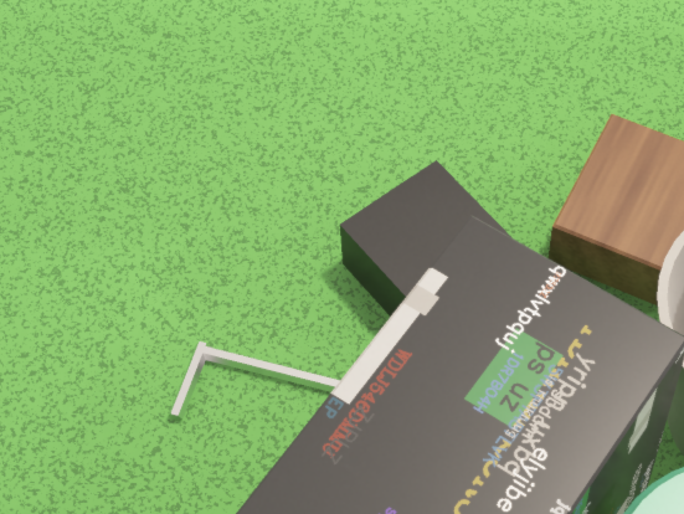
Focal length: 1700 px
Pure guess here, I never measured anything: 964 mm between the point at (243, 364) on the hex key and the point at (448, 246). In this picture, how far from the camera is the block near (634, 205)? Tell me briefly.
Looks like 586 mm.
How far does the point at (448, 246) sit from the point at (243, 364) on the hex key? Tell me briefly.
Just about 177 mm.
